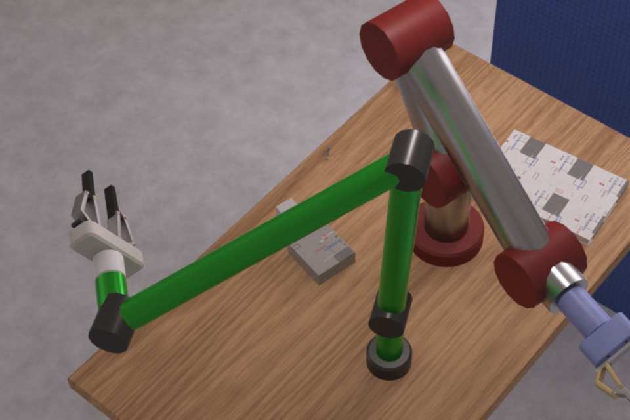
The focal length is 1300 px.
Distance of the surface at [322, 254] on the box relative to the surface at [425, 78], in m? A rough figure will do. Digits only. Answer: 0.4
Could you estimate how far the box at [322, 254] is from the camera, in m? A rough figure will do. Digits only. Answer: 2.1
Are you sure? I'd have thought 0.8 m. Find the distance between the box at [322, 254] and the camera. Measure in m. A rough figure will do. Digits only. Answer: 2.1
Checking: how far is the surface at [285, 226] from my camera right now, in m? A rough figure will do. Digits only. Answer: 1.6
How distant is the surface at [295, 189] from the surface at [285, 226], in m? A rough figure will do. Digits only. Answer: 0.6
